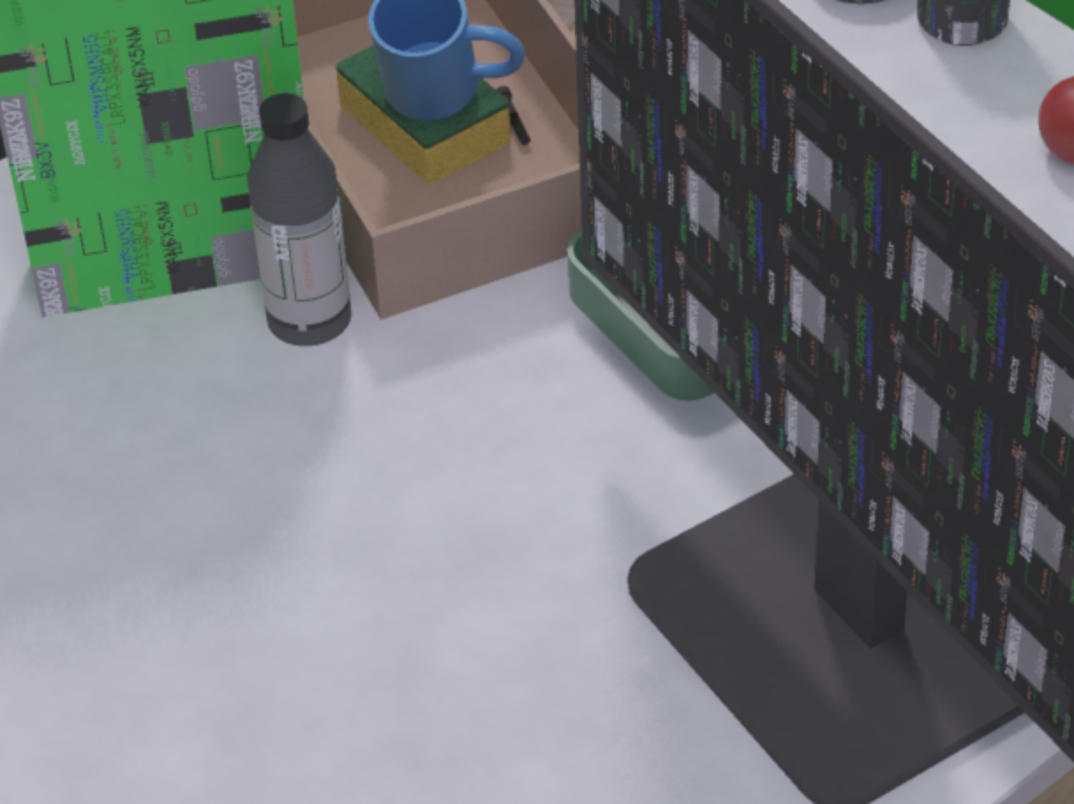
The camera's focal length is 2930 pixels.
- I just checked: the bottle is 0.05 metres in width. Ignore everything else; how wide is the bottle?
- 0.05 metres
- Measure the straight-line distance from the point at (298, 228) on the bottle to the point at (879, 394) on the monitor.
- Straight line: 0.42 metres.
